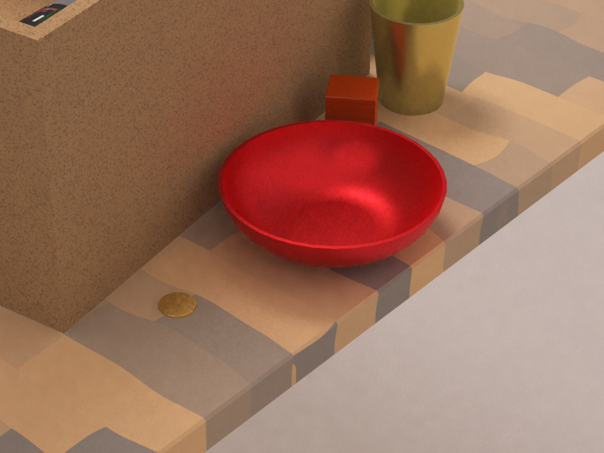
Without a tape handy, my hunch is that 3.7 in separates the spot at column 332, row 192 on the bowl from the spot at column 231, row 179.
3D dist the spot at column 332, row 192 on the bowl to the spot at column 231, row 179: 3.2 in
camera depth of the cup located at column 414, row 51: 51.4 in
